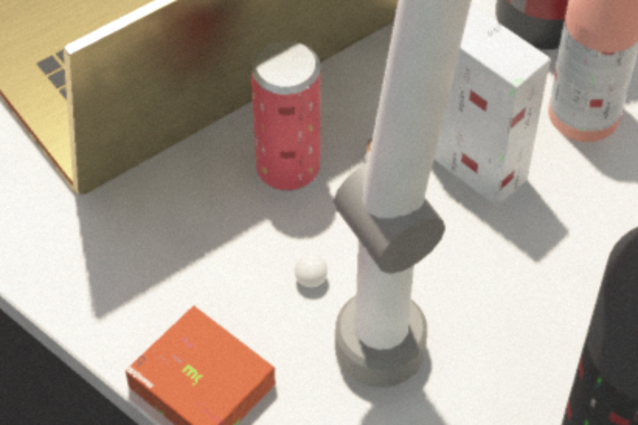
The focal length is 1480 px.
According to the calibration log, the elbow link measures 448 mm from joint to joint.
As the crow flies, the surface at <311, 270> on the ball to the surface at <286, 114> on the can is 123 mm.
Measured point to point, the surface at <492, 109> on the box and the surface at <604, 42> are 107 mm apart.
